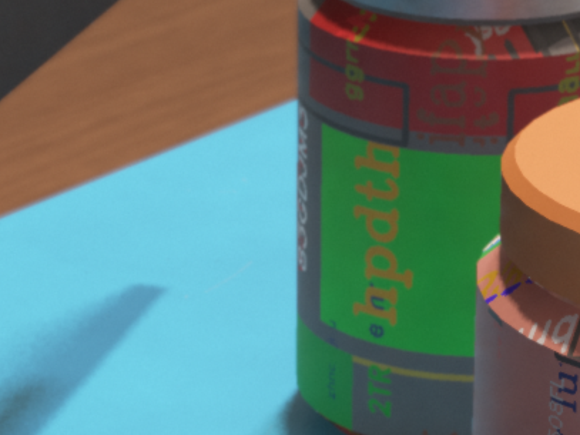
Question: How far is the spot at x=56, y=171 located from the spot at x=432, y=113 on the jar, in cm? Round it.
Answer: 242 centimetres.

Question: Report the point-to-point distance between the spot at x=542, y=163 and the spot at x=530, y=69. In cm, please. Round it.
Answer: 13 centimetres.

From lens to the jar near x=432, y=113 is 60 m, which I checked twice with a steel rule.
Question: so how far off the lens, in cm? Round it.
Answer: 60 m can't be right. It looks like about 60 centimetres.

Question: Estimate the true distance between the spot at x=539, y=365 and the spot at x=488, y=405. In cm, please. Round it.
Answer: 2 centimetres.

